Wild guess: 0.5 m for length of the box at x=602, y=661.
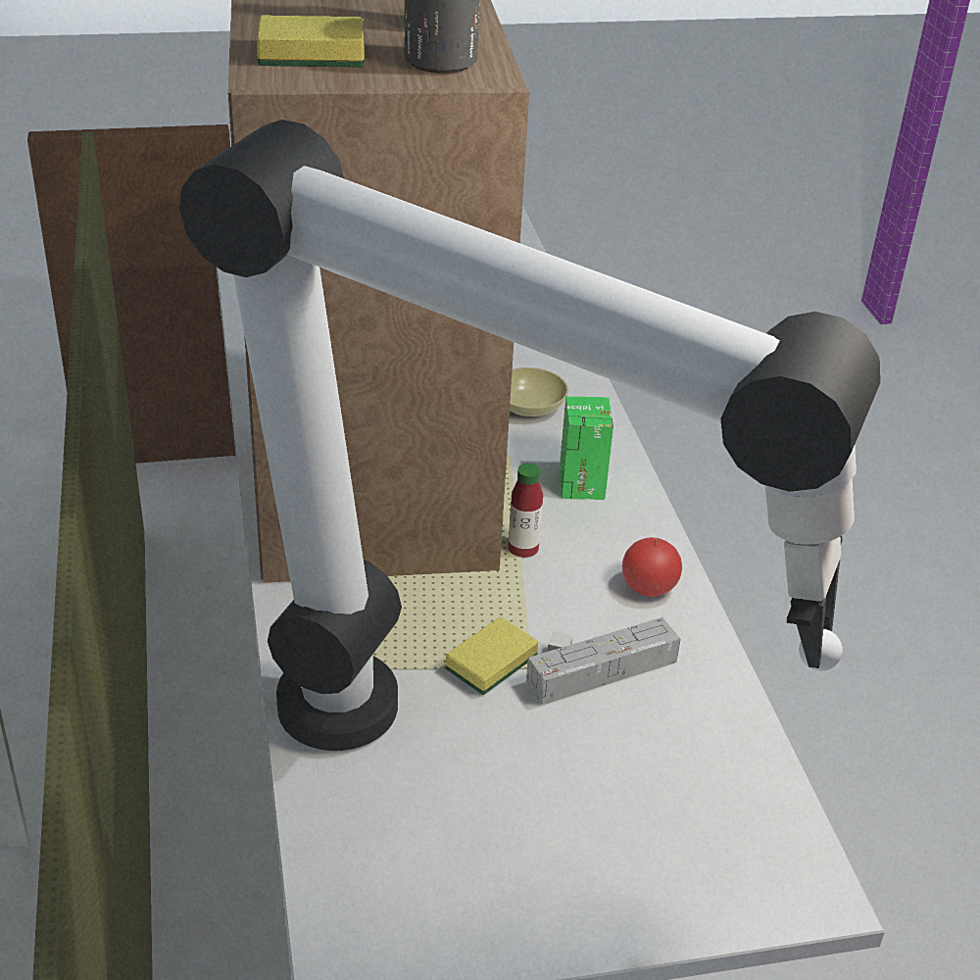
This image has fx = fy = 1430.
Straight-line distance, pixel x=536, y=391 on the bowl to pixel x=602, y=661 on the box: 0.65 m.
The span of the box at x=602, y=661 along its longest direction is 0.2 m.
